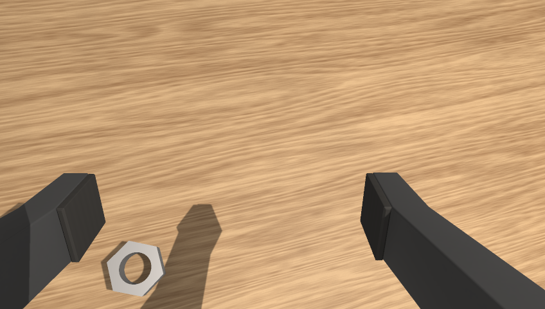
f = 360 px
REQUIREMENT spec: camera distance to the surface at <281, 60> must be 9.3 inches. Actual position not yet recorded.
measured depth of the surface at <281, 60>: 10.2 inches
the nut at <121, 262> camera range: 7.6 inches
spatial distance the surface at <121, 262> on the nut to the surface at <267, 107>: 5.1 inches
